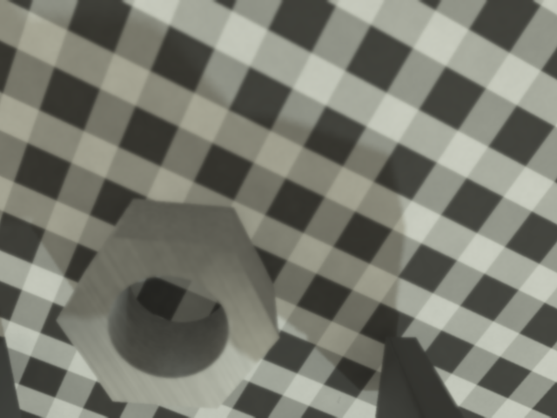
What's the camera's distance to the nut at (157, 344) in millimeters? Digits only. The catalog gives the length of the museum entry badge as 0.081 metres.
117

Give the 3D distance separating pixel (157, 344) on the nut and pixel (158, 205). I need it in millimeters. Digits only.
32

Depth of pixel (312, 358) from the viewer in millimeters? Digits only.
133

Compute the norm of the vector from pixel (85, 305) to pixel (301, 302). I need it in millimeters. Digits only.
51

